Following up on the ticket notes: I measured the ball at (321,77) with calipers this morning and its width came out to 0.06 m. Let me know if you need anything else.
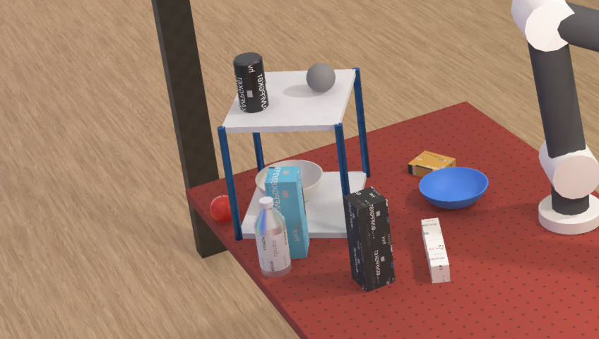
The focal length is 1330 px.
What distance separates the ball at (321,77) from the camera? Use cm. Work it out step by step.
Actual size = 6.0 cm (your figure)
Endpoints: (306, 77), (335, 77)
Apparent size = 335 - 306 = 29 px
Depth = focal length · actual size / apparent size = 1330 · 6.0 / 29 = 275.2 cm
